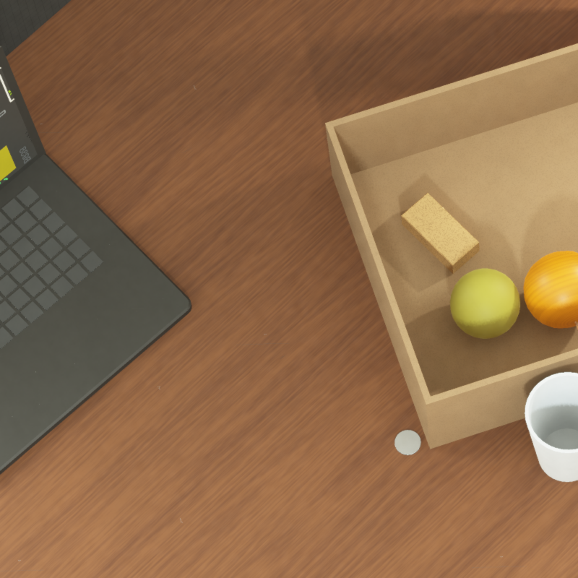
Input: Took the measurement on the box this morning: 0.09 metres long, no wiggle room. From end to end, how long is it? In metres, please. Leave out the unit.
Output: 0.09
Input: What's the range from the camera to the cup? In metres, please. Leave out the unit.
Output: 3.74
